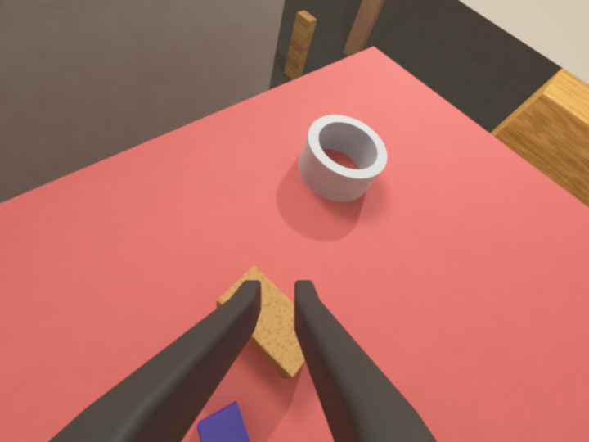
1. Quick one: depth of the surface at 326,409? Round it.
Somewhere near 7cm.
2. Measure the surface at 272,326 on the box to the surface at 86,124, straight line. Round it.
Just about 56cm.
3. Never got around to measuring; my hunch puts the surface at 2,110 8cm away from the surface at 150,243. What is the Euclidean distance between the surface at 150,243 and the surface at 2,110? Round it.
About 40cm apart.
